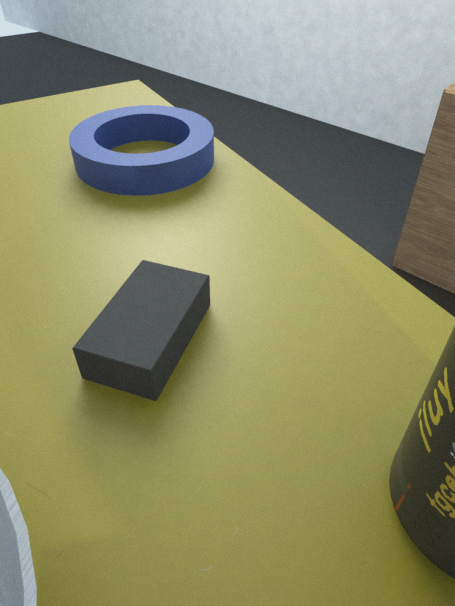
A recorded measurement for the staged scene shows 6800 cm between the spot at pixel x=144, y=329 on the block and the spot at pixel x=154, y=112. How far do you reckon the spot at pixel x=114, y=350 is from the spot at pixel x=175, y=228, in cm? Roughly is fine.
13 cm
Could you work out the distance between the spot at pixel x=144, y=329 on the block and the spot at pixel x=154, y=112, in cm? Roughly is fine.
It looks closer to 26 cm, so I'd double-check that 6800 cm.
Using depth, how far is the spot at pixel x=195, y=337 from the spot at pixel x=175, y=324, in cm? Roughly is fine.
3 cm
